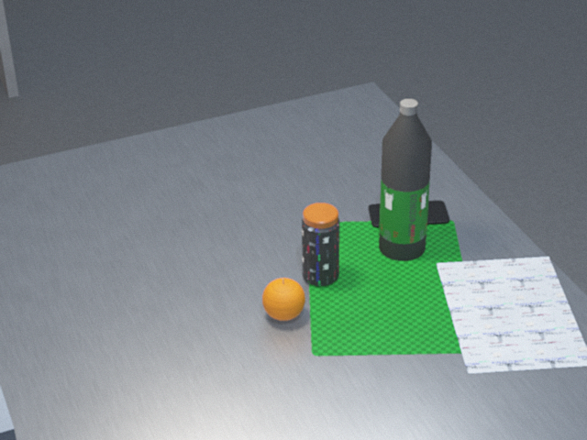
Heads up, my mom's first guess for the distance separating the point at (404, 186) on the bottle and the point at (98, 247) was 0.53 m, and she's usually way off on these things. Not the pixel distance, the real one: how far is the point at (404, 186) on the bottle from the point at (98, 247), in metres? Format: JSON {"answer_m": 0.6}
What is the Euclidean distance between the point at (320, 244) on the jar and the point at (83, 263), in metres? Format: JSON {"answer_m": 0.46}
